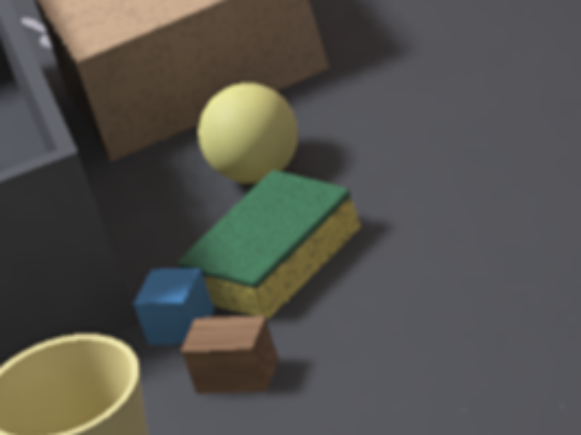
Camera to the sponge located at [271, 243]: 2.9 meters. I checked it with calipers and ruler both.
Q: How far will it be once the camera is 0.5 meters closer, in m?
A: 2.4 meters.
